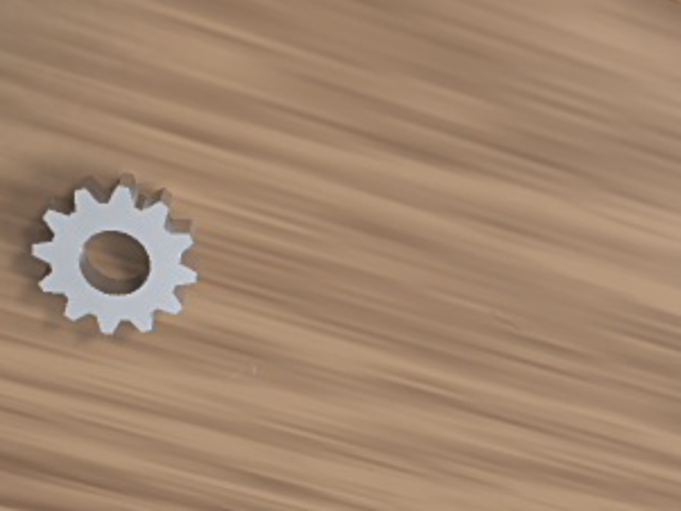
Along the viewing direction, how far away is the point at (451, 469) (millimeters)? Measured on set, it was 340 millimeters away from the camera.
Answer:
340 millimeters
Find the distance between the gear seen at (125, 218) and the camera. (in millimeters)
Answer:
Roughly 275 millimeters
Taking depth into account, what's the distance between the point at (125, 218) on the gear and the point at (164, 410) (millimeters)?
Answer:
Roughly 82 millimeters
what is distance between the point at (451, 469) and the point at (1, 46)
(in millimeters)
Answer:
Roughly 215 millimeters
